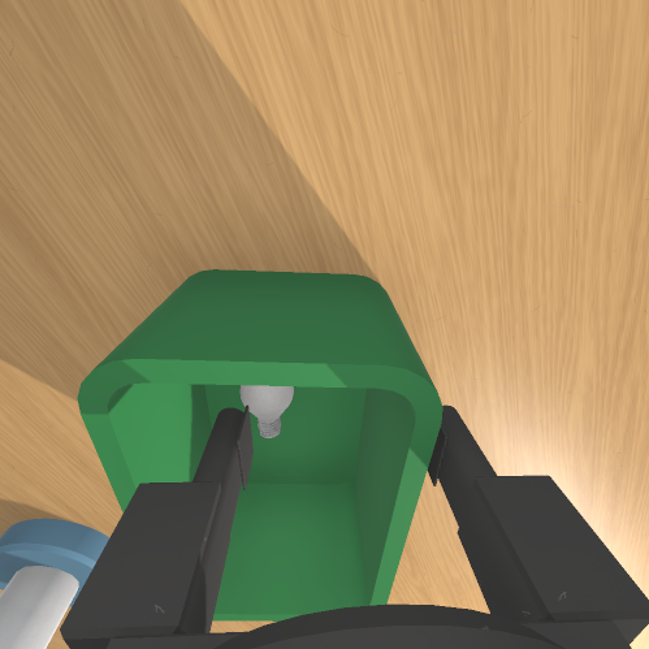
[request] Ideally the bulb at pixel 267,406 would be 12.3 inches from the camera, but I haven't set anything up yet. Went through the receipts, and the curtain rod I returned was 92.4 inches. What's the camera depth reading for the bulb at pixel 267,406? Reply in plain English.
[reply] The z-distance from the camera to the bulb at pixel 267,406 is 5.8 inches.
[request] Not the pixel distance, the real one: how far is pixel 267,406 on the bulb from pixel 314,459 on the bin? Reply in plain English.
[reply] Pixel 267,406 on the bulb and pixel 314,459 on the bin are 3 inches apart.
